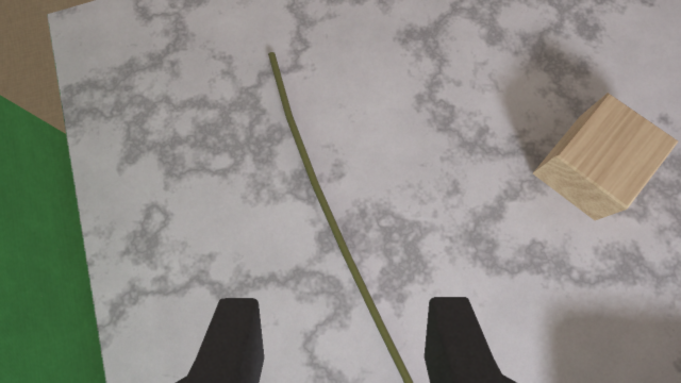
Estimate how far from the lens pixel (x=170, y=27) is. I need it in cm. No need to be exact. 42 cm
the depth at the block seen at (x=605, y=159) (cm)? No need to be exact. 32 cm
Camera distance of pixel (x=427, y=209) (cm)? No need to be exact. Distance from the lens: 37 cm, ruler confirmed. 37 cm
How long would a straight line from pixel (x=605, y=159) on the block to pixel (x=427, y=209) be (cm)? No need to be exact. 14 cm
